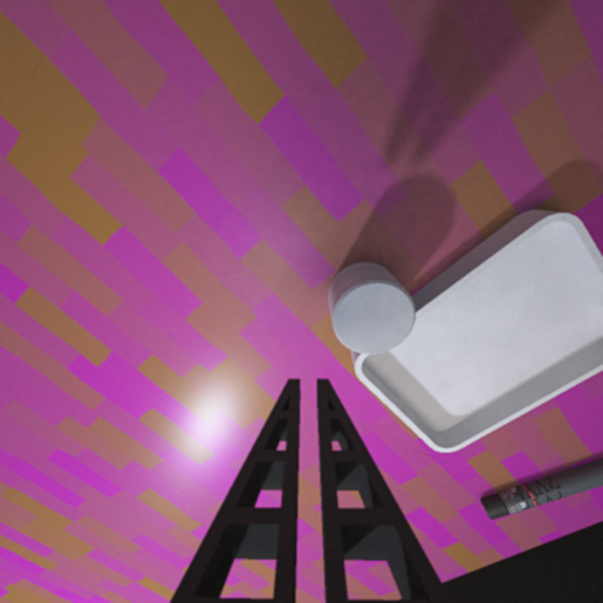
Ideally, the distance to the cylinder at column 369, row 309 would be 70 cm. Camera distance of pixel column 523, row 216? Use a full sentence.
The distance from the camera to pixel column 523, row 216 is 13.9 cm.
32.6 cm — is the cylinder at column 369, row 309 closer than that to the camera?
Yes
